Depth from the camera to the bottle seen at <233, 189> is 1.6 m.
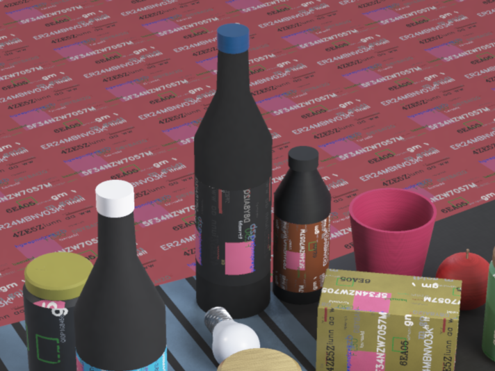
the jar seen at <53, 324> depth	1.51 m
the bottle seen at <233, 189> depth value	1.6 m
